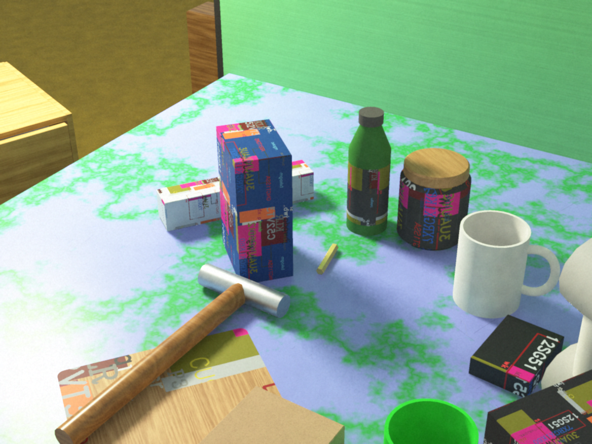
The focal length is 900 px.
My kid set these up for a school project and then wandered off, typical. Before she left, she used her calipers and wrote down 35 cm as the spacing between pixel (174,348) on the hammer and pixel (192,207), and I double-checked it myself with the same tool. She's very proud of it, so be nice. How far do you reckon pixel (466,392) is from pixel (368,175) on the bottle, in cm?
about 40.5 cm
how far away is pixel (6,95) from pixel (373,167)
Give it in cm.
about 116.5 cm
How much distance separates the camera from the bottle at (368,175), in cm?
about 141.9 cm
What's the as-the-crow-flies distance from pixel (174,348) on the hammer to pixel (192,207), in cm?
35 cm
